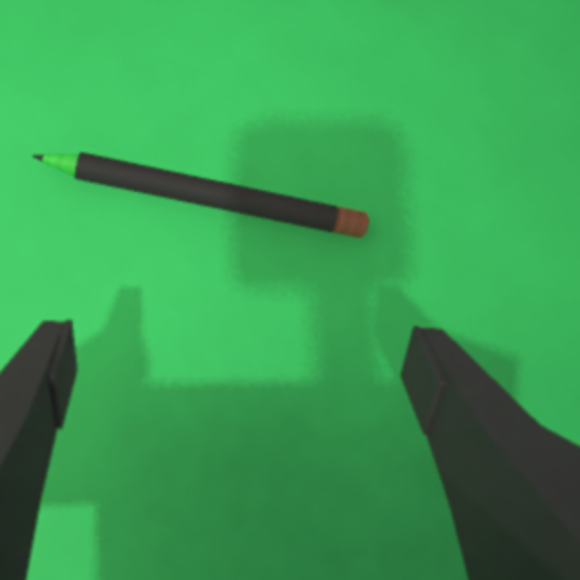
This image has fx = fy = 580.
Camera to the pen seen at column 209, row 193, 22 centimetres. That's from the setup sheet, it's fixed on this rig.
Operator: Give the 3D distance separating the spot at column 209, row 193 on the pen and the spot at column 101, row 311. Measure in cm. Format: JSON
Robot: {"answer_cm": 6.1}
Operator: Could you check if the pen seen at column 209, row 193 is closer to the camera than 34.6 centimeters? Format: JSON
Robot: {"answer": true}
